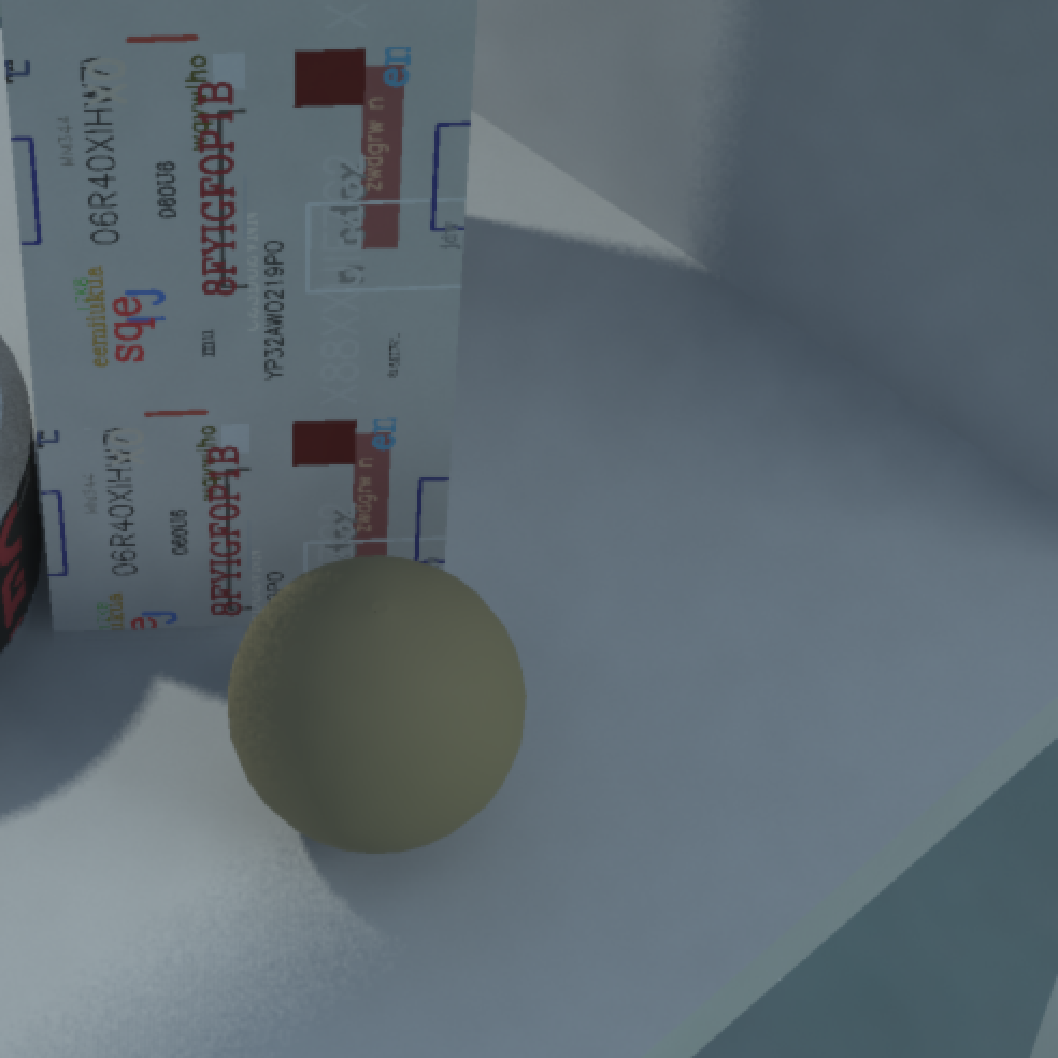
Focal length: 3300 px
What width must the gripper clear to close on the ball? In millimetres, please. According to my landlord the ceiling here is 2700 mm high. 41 mm
